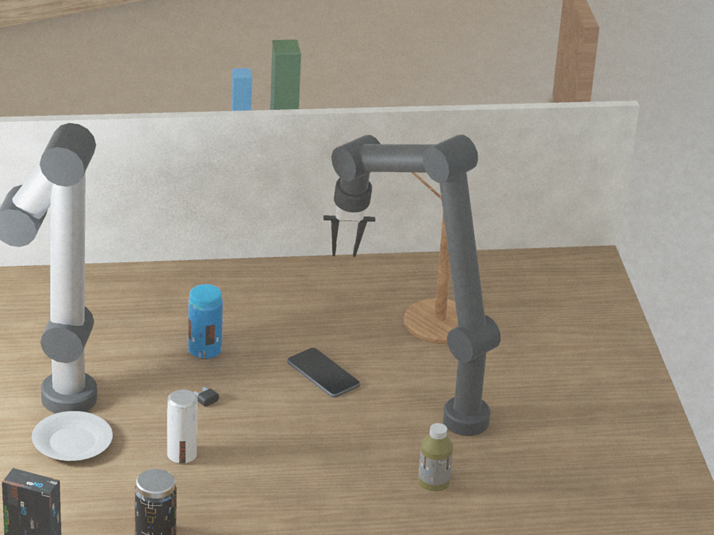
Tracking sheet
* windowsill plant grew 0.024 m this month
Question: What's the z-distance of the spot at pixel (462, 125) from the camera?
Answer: Approx. 4.6 m

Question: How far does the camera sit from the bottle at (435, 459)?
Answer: Approx. 4.07 m

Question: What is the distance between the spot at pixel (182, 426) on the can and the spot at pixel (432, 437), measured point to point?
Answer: Approx. 0.45 m

